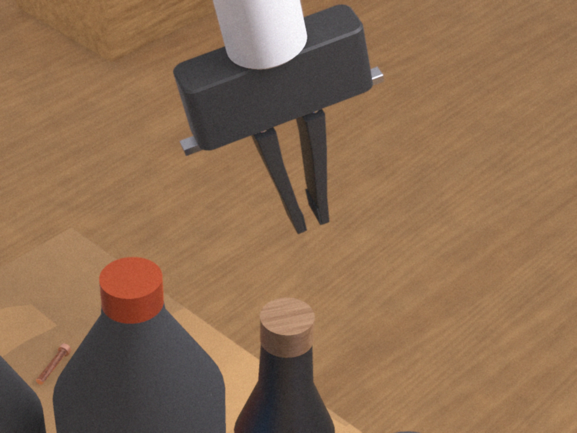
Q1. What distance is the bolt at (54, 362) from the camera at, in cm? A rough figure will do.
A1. Along the camera's viewing axis, the bolt at (54, 362) is 102 cm out.

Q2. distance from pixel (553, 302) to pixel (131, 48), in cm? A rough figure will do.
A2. The Euclidean distance from pixel (553, 302) to pixel (131, 48) measures 109 cm.

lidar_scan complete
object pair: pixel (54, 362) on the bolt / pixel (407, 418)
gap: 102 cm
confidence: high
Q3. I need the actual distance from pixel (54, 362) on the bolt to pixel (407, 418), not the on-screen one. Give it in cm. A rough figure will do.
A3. In the real scene, pixel (54, 362) on the bolt and pixel (407, 418) are separated by 102 cm, point to point.

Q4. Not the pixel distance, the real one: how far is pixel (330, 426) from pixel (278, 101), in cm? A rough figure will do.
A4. Straight-line distance, pixel (330, 426) to pixel (278, 101): 18 cm.

